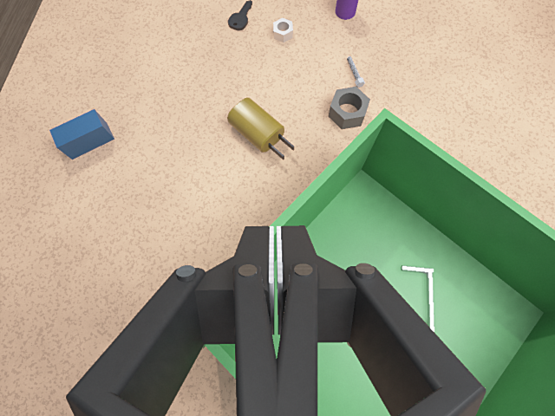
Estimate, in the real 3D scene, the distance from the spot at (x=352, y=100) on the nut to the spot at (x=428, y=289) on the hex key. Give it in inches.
About 7.1 inches.
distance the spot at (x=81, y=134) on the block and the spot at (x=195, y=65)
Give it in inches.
About 5 inches.
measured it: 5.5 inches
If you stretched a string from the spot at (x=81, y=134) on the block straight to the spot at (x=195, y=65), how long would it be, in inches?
5.5 inches.
